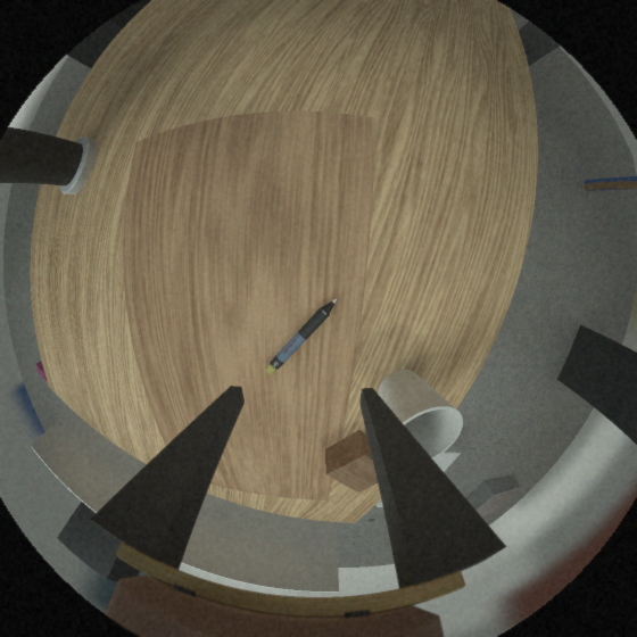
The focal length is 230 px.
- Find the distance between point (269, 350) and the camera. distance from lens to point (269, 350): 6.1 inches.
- 6.1 inches
